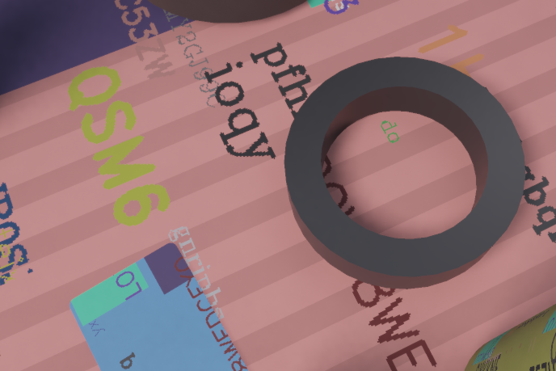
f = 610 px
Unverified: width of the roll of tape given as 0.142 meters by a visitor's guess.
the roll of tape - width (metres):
0.109
